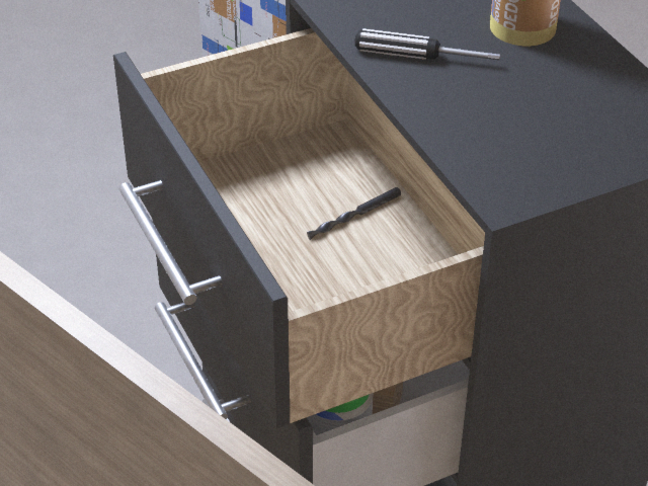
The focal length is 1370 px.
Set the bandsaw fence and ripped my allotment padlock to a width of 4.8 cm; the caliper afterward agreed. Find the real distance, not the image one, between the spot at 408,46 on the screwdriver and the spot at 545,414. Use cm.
Approx. 34.8 cm.
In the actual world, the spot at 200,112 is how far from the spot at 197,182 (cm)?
Approx. 21.7 cm.
